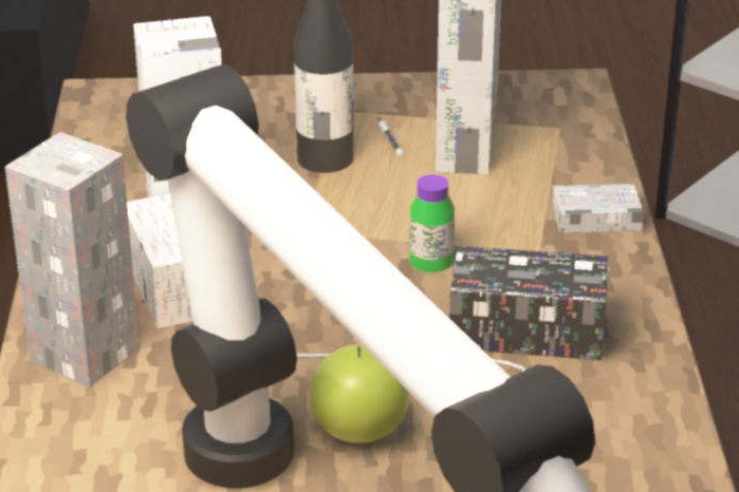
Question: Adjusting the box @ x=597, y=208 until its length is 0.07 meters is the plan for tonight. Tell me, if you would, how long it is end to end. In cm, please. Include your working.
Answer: Depth ≈ 178.5 cm
Endpoints: (554, 209), (641, 207)
Span in pixels = sqrt((641 - 554)^2 + (209 - 207)^2) = 87 px
Focal length ≈ 1820 px
Actual span = depth * span in pixels / focal length = 178.5 * 87 / 1820 = 8.5 cm
